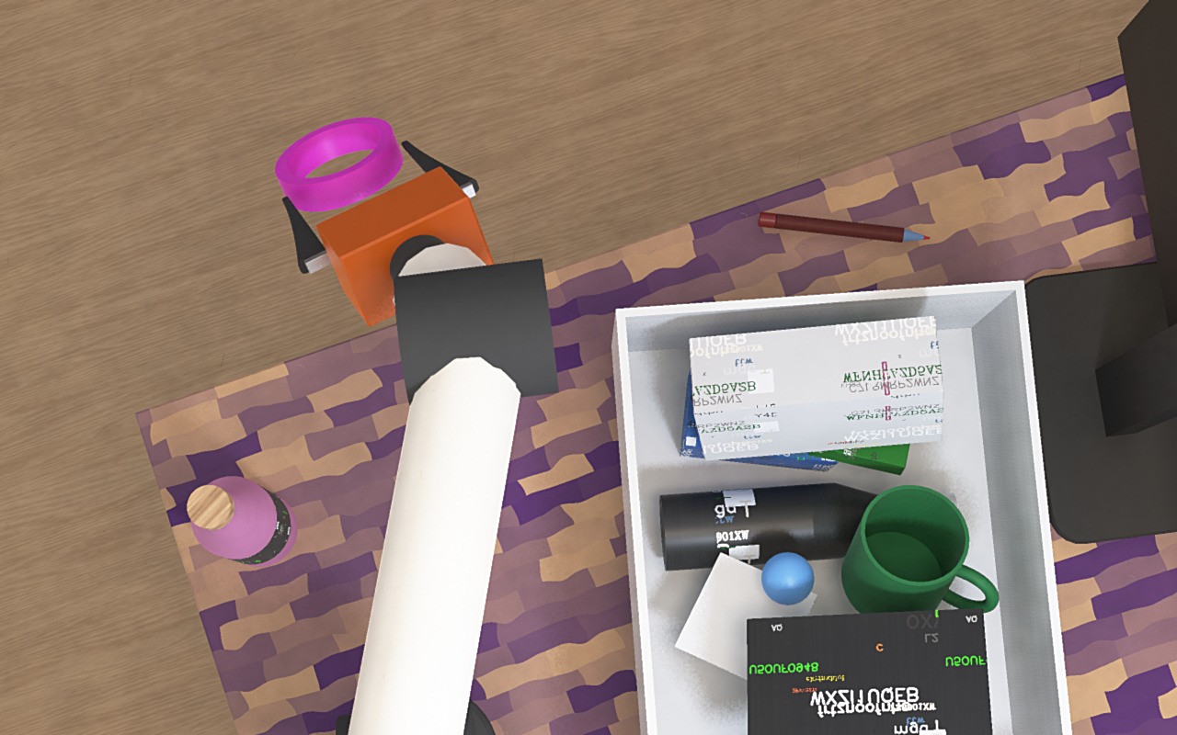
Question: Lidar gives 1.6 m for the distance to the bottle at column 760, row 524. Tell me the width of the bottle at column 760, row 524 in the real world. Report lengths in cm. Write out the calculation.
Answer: Distance ≈ 160.0 cm (your figure)
Edge pixels: (767, 487), (772, 555)
Apparent span = √((772 − 767)² + (555 − 487)²) = 68 px
Focal length ≈ 2010 px
Actual span = distance × apparent span / focal length = 160.0 × 68 / 2010 = 5.4 cm
